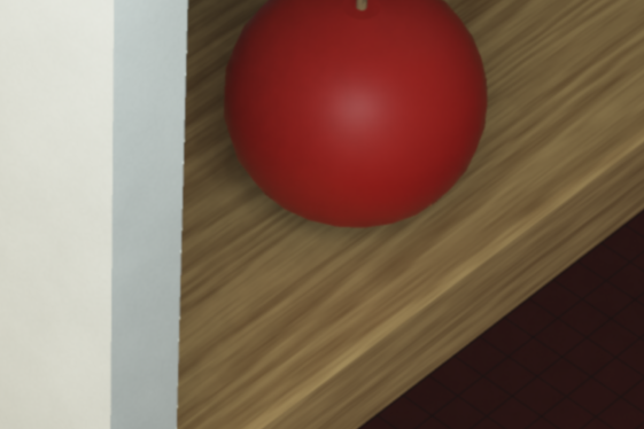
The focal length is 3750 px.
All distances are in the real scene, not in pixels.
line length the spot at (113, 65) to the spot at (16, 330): 3.8 inches
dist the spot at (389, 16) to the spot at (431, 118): 1 inch
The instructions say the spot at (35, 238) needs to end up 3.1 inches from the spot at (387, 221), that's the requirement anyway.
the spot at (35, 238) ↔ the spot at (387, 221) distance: 5.6 inches
